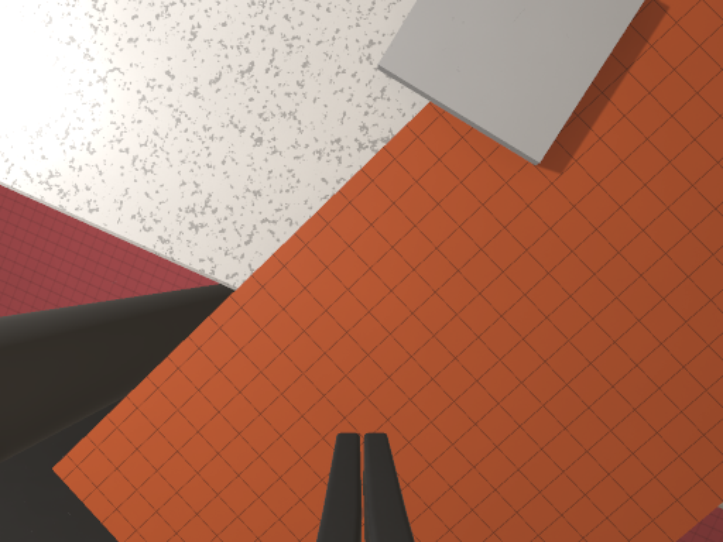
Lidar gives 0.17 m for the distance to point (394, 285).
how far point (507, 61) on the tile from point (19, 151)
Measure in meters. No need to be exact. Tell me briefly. Taking depth into account, point (507, 61) on the tile and point (19, 151) are 0.21 m apart.
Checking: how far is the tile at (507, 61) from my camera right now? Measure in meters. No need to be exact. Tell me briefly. The tile at (507, 61) has a depth from the camera of 0.16 m.
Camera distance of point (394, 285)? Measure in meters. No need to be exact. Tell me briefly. In camera coordinates, point (394, 285) has a depth of 0.17 m.
